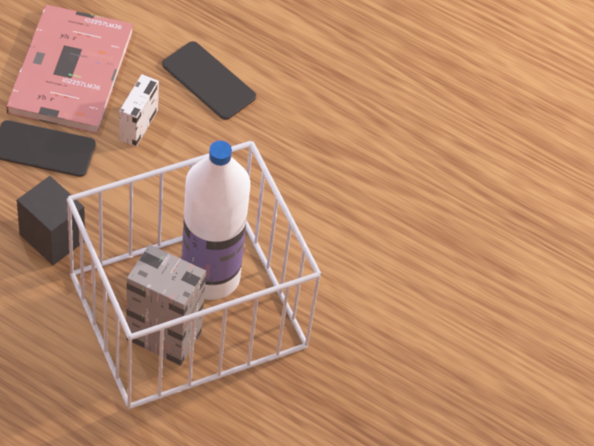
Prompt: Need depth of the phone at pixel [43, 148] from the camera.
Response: 2.74 meters.

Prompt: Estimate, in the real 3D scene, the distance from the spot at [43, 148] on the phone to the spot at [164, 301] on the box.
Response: 0.43 meters.

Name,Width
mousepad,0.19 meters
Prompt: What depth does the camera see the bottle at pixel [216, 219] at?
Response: 2.45 meters.

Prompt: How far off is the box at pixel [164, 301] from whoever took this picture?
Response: 2.43 meters.

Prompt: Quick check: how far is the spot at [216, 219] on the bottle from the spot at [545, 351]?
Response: 0.54 meters.

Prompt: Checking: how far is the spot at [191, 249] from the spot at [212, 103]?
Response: 0.36 meters.

